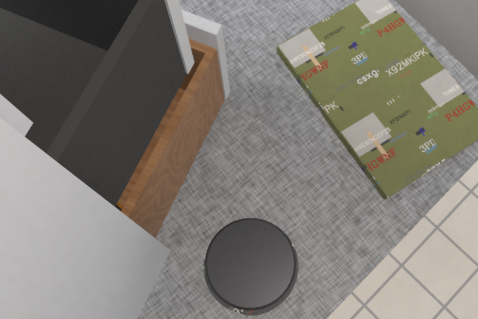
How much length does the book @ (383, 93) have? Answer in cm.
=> About 22.2 centimetres
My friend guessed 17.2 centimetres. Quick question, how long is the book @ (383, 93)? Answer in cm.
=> About 22.2 centimetres
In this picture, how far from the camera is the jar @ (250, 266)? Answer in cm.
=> About 39.1 centimetres
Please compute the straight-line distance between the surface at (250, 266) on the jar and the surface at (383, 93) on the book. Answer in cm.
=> About 27.9 centimetres
